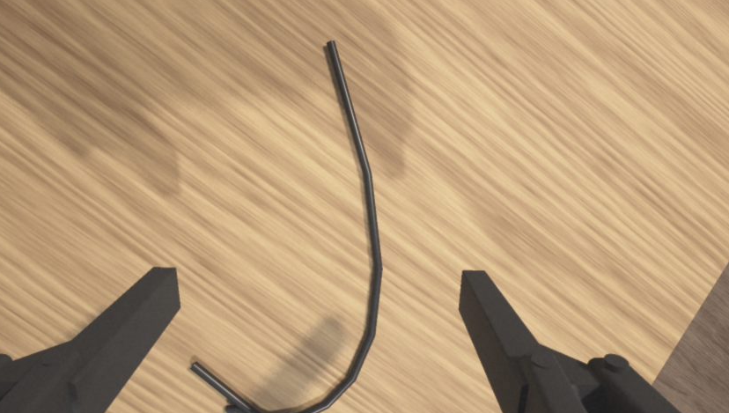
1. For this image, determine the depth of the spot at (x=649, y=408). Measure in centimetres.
Along the camera's viewing axis, the spot at (x=649, y=408) is 8.1 cm out.
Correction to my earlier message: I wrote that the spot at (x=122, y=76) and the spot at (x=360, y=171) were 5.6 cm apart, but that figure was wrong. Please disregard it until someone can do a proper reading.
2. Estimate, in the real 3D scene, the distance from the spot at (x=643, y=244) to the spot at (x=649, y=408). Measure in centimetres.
The distance from the spot at (x=643, y=244) to the spot at (x=649, y=408) is 16.1 cm.
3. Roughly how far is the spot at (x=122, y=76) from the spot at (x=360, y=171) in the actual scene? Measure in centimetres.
A string stretched from the spot at (x=122, y=76) to the spot at (x=360, y=171) would measure 10.6 cm.
